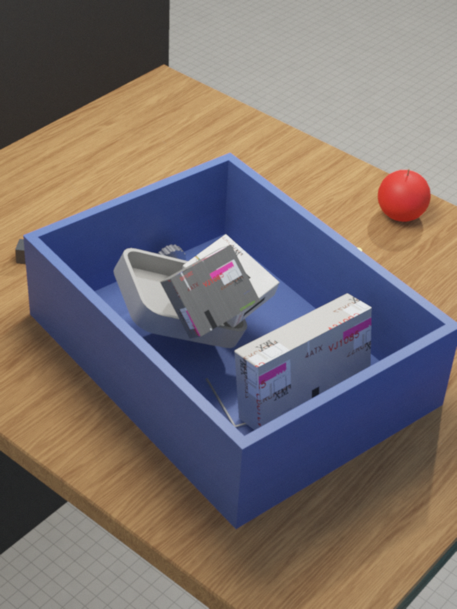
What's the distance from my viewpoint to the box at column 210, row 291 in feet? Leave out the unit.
4.1
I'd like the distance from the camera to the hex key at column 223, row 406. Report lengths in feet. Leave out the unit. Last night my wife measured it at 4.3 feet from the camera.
4.3
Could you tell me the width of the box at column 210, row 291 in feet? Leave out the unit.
0.3
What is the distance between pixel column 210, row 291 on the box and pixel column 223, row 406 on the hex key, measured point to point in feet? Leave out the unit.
0.4
